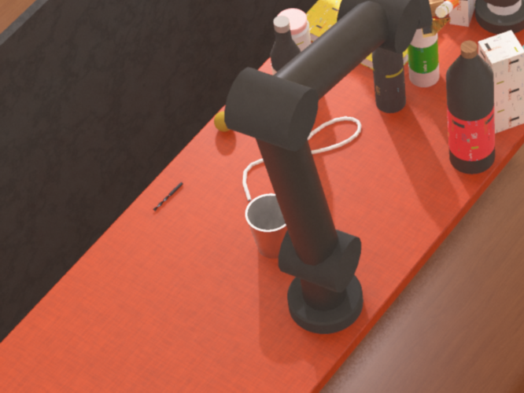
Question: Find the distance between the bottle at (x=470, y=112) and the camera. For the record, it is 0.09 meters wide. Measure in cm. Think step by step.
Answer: True size = 9.0 cm, as given
Endpoints: (447, 108), (493, 107)
Size in the image = sqrt((493 - 447)^2 + (108 - 107)^2) = 46 px
Focal length: about 2180 px
Distance from the camera = focal length * true size / size in the image = 2180 * 9.0 / 46 = 426.5 cm
